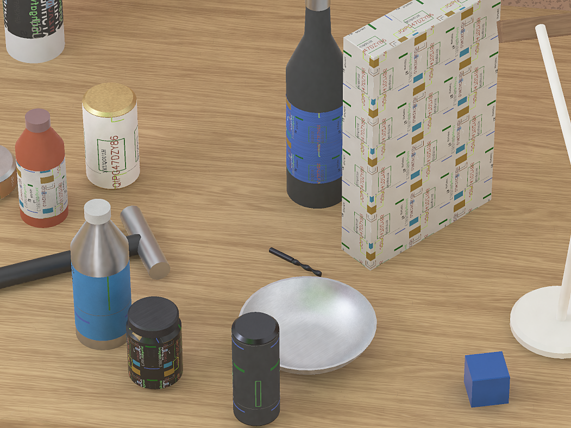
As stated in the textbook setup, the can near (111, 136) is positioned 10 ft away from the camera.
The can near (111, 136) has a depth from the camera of 10 ft.
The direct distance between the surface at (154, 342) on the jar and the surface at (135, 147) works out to 1 ft.
